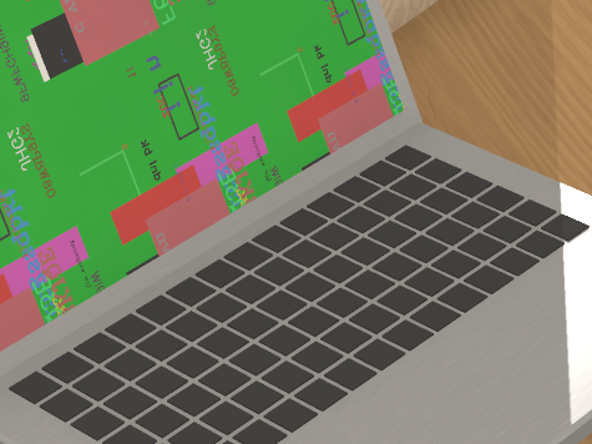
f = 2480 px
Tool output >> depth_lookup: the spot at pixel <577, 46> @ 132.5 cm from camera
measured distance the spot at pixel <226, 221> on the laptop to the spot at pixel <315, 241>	4.3 cm
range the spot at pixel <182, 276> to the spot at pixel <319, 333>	7.7 cm
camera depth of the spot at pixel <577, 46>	132.5 cm
